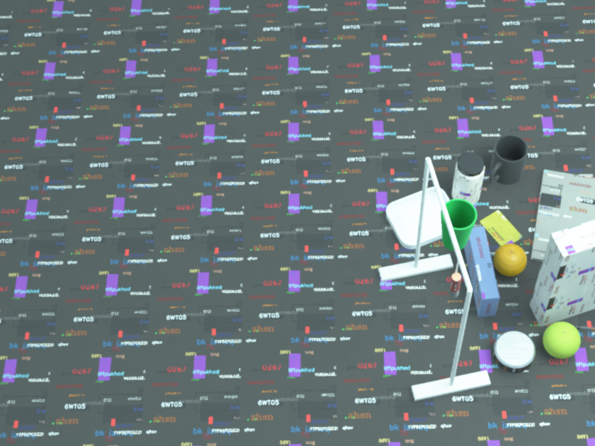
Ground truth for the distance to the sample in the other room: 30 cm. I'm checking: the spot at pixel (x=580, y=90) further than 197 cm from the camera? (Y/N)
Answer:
Y
